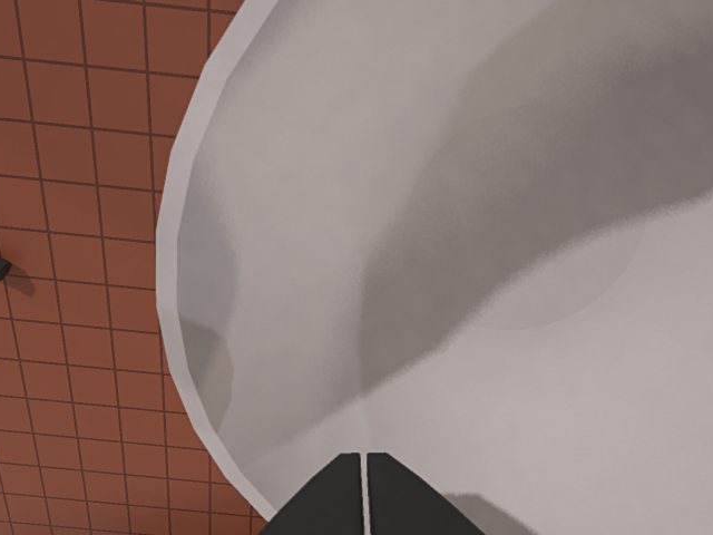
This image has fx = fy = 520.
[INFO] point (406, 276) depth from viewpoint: 12.3 centimetres.
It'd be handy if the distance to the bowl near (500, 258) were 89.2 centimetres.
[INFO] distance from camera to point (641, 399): 12.4 centimetres.
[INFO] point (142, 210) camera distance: 11.9 centimetres.
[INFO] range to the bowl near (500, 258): 12.1 centimetres.
